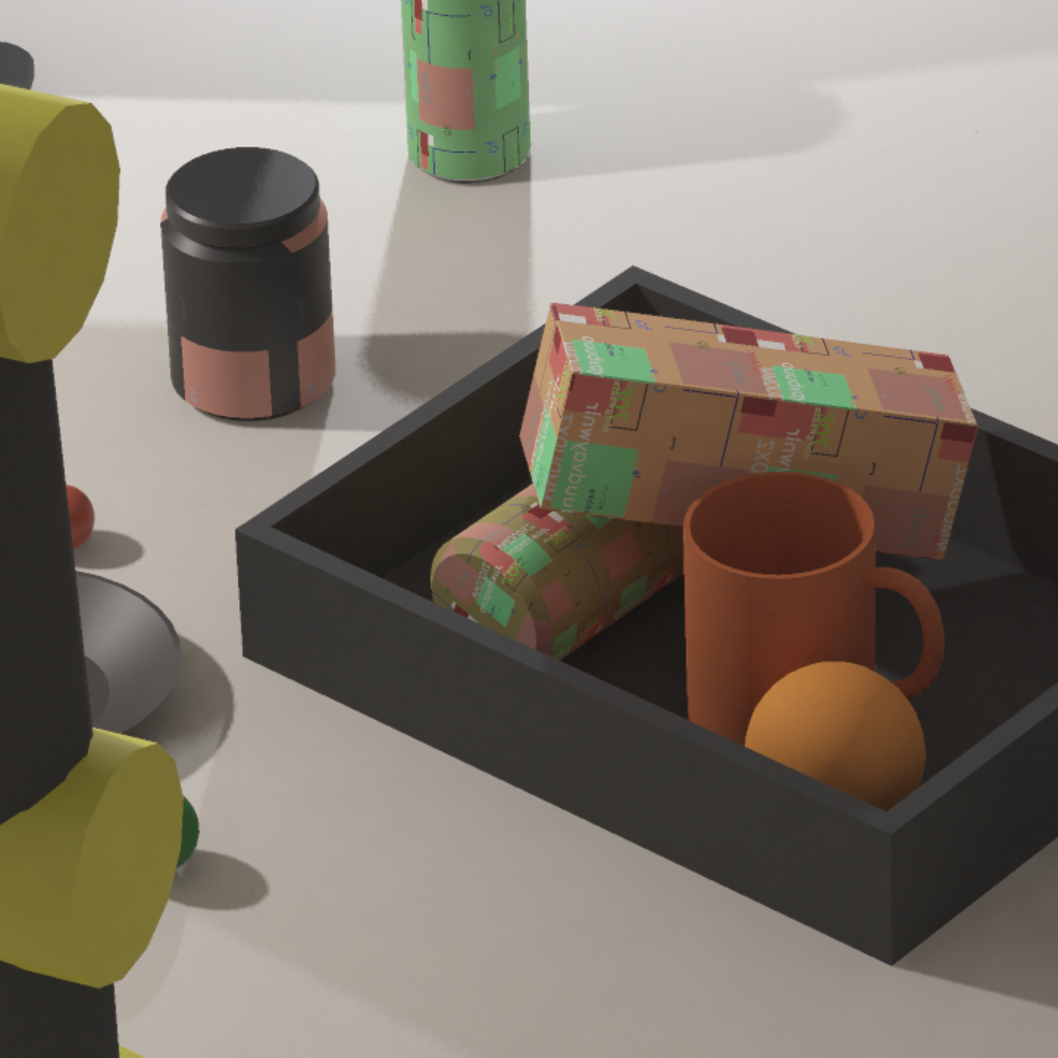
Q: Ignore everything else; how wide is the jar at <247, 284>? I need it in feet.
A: 0.3
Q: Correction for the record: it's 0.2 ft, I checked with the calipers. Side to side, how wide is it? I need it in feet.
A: 0.2
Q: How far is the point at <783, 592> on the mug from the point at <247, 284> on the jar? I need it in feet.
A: 1
